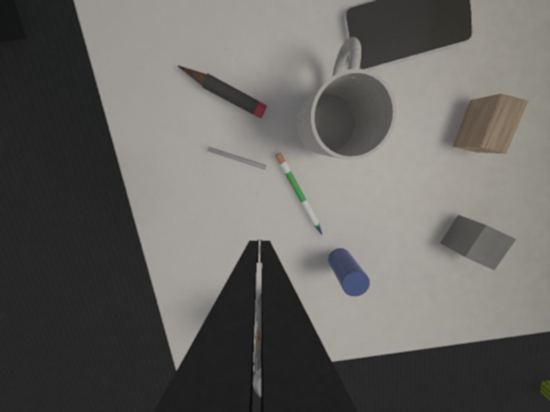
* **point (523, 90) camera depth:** 313mm
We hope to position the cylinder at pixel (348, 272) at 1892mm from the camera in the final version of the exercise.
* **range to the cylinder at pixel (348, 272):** 292mm
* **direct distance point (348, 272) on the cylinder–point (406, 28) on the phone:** 284mm
